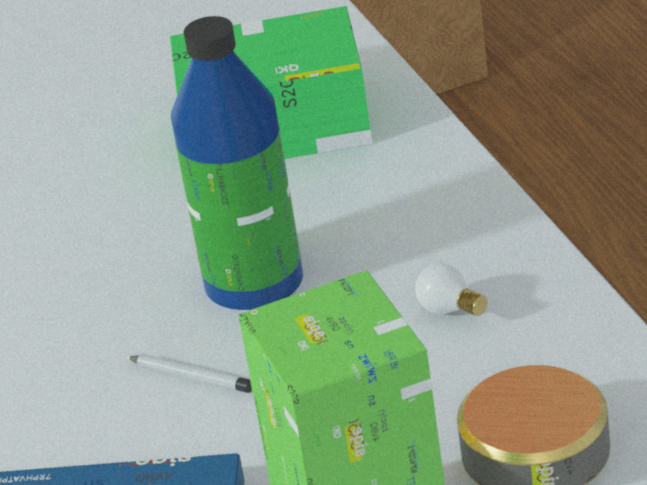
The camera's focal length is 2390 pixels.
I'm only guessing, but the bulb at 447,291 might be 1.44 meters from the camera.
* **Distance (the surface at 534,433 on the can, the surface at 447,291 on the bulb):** 0.16 meters
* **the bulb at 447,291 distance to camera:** 1.46 meters
